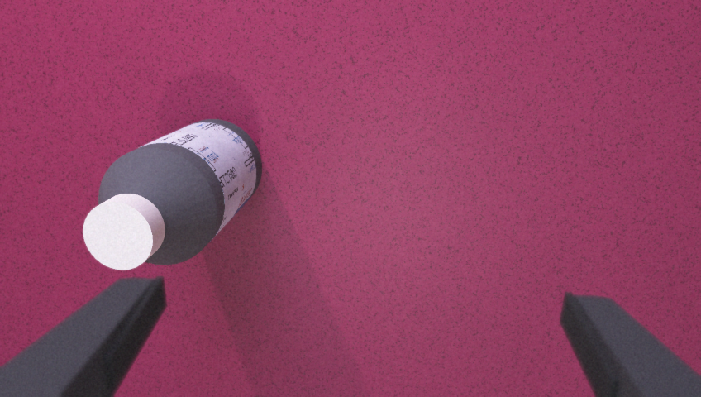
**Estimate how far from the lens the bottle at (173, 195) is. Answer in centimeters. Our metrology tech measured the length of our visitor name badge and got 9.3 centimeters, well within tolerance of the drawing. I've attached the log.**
26.9 centimeters

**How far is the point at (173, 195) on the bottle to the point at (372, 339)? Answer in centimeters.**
18.7 centimeters

